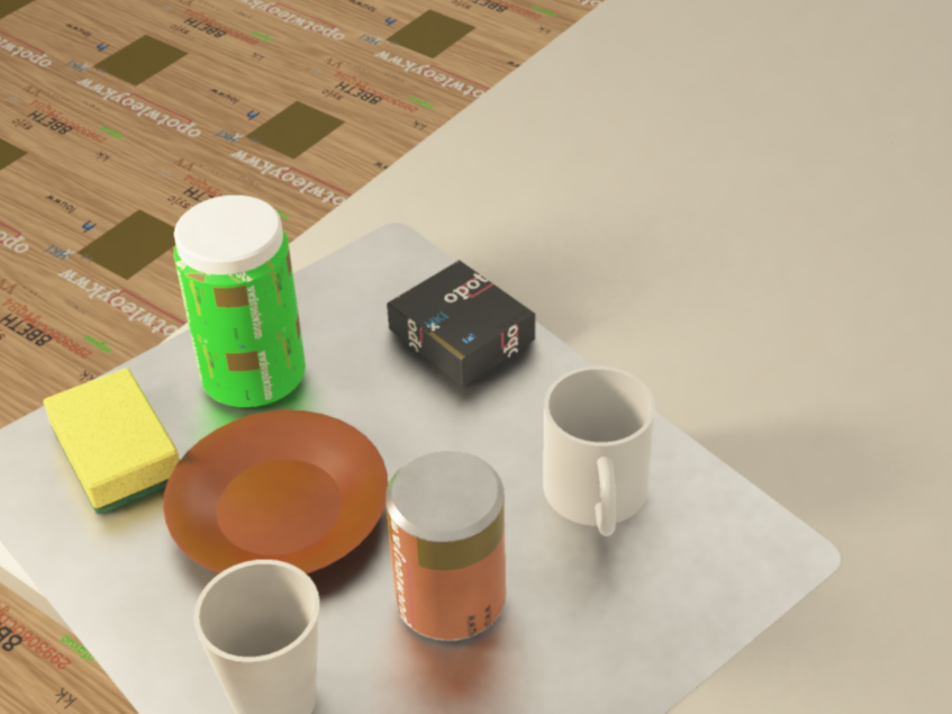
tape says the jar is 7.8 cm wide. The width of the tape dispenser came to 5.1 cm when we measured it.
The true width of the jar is 7.8 cm.
